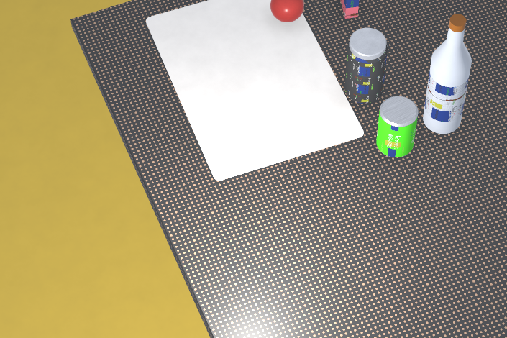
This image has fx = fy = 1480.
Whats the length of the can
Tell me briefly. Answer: 0.4 ft or so.
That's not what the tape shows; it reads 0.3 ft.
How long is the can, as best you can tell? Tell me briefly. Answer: It's 0.3 ft long.
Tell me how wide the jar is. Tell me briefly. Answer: 0.2 ft wide.
